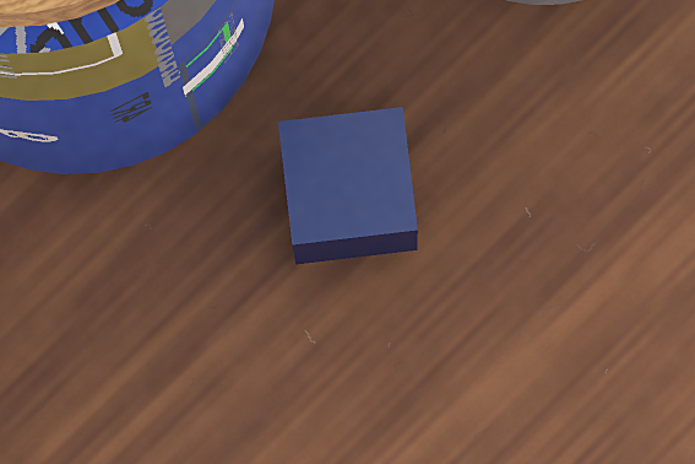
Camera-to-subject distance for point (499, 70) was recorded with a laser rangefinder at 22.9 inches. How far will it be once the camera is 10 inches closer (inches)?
12.9 inches
